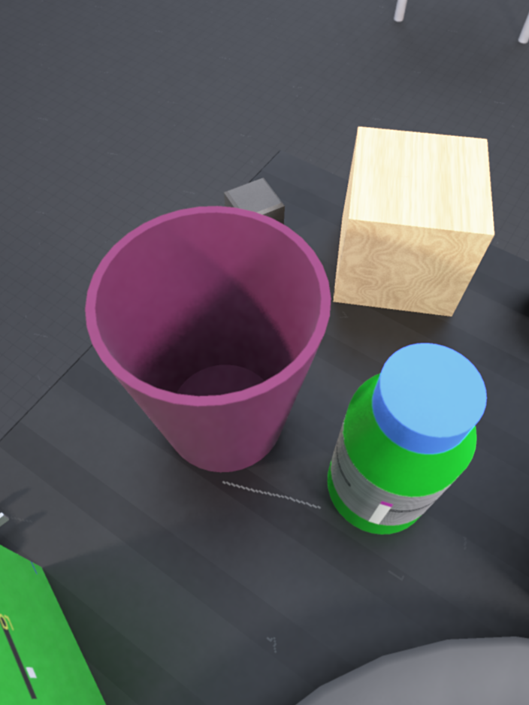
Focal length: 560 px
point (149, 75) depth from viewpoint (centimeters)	160.8
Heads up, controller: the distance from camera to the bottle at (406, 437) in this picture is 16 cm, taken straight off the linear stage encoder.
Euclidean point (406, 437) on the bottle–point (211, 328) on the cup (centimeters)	10.7
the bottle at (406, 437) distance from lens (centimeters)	16
